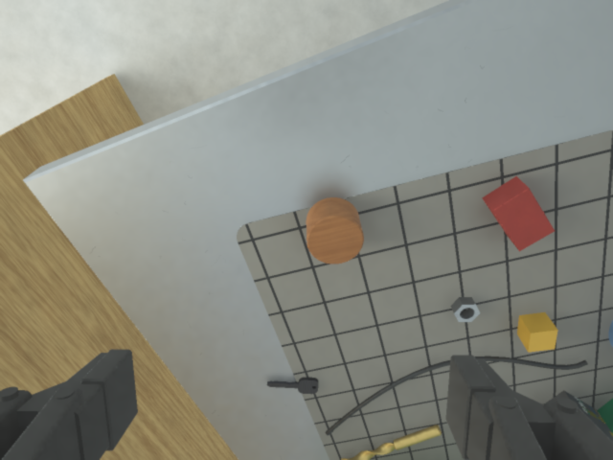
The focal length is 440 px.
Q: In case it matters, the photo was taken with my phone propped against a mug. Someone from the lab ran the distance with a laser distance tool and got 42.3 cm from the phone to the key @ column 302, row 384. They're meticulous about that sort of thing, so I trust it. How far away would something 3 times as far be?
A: 126.9 cm
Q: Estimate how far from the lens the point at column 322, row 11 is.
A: approximately 103.2 cm
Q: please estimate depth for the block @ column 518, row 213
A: approximately 31.2 cm
